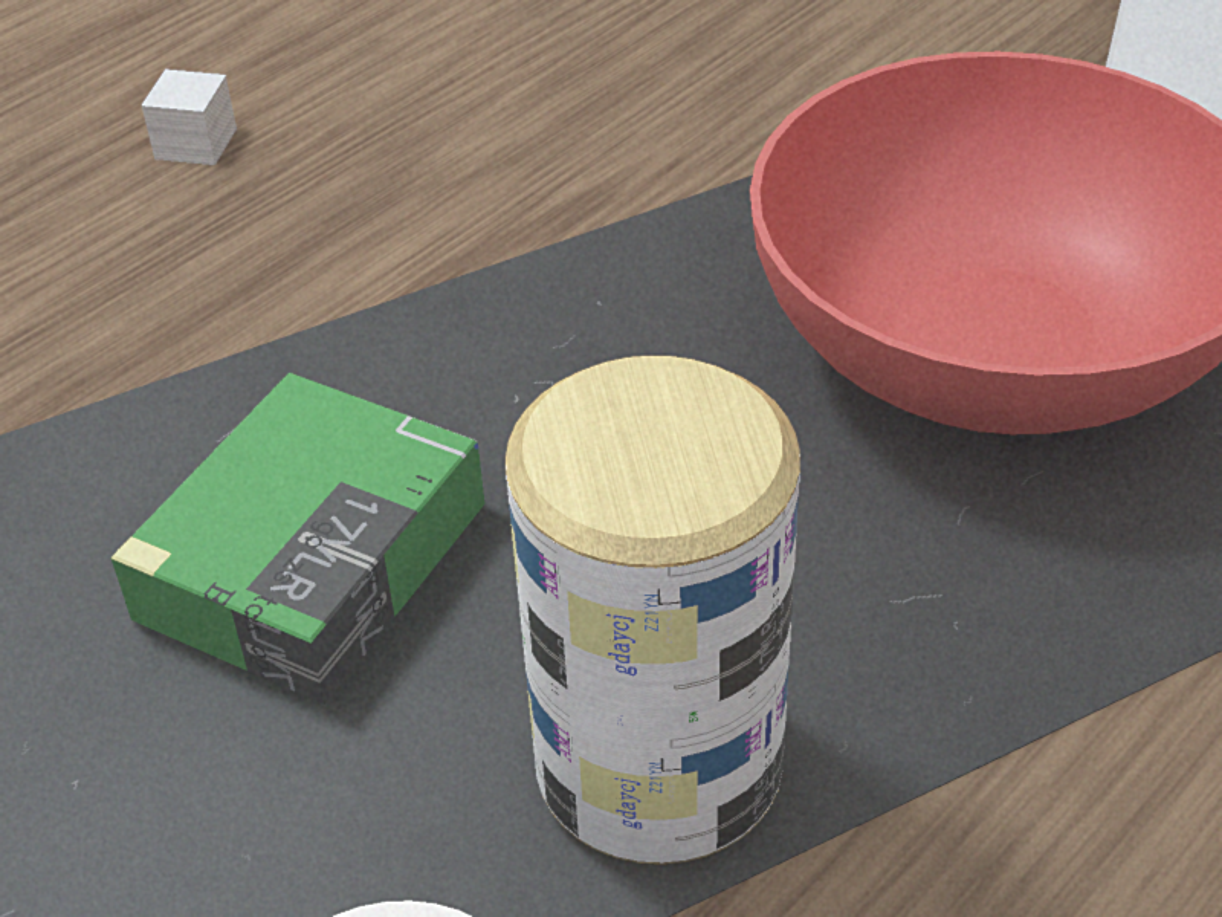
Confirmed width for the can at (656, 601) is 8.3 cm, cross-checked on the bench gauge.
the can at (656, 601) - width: 8.3 cm
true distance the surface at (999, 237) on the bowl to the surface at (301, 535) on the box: 35.8 cm
